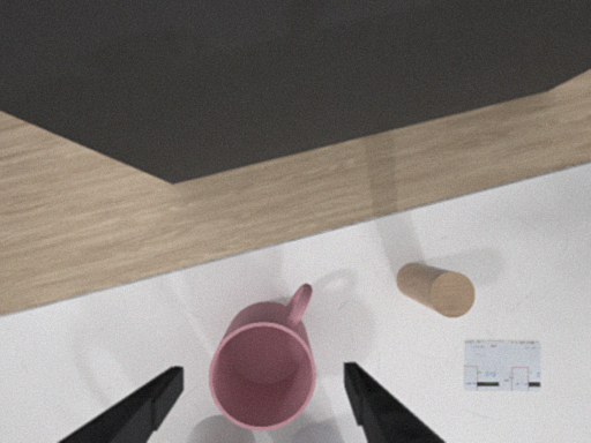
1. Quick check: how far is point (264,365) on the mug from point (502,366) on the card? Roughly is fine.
26 centimeters.
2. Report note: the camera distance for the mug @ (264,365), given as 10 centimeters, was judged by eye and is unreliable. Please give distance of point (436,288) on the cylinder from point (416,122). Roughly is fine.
115 centimeters.
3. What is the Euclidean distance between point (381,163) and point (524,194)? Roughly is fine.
95 centimeters.
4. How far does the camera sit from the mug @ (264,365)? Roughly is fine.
35 centimeters.
